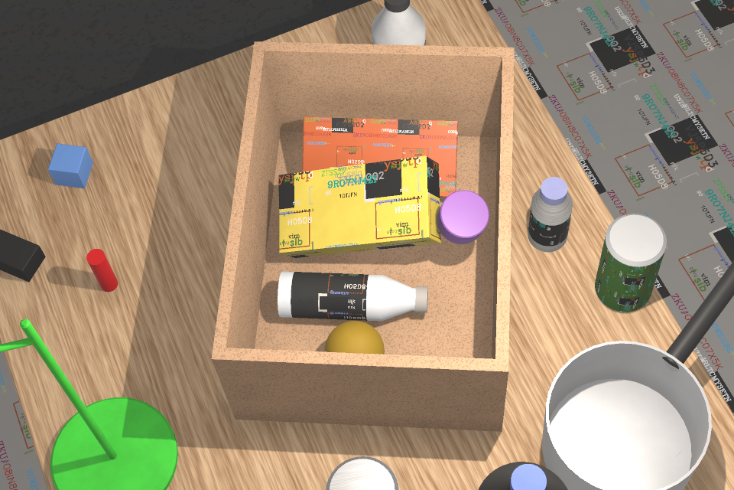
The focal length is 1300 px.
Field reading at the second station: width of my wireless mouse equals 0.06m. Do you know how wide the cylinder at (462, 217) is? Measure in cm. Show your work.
Depth ≈ 144.5 cm
Edge pixels: (441, 206), (484, 227)
Size in pixels = √((484 − 441)² + (227 − 206)²) = 48 px
Actual size = depth × size in pixels / focal length = 144.5 × 48 / 1300 = 5.3 cm
